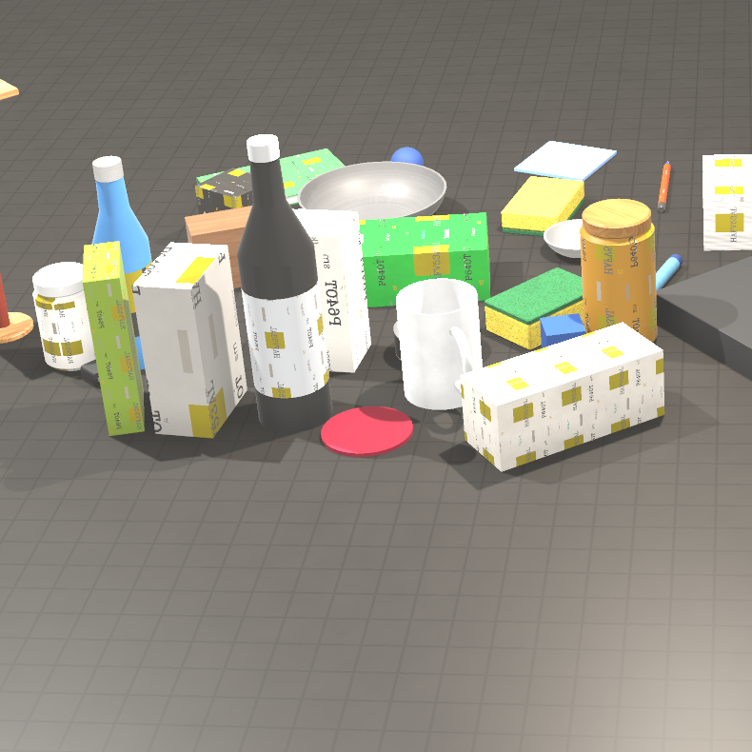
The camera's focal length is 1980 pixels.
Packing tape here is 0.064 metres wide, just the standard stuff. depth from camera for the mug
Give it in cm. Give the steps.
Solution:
Physical size ≈ 13.5 cm
Opposite edges: (435, 279), (444, 409)
Apparent size = √((444 − 435)² + (409 − 279)²) = 130 px
Distance from the camera = focal length × physical size / apparent size = 1980 × 13.5 / 130 = 205.6 cm
